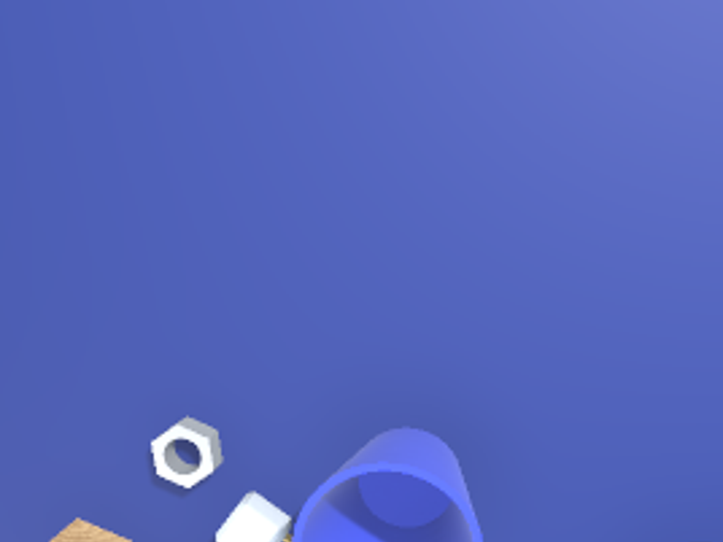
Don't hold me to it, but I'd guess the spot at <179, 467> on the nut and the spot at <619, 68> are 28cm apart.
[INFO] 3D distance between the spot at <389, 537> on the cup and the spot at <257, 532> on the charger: 5.8cm.
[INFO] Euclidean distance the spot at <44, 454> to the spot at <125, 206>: 12.1cm.
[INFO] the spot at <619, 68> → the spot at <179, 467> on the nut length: 25.1cm.
